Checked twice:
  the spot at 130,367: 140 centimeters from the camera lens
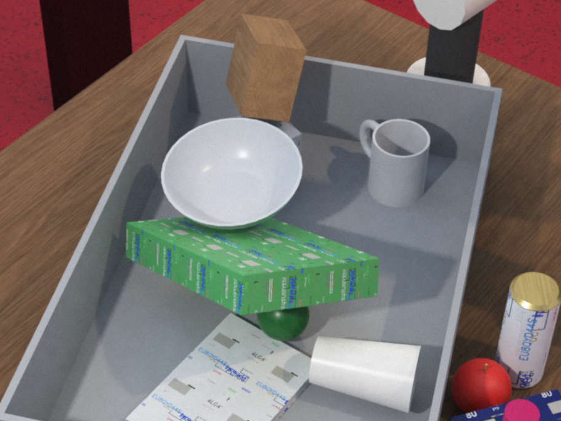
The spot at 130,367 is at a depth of 140 centimeters.
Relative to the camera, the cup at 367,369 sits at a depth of 133 centimeters.
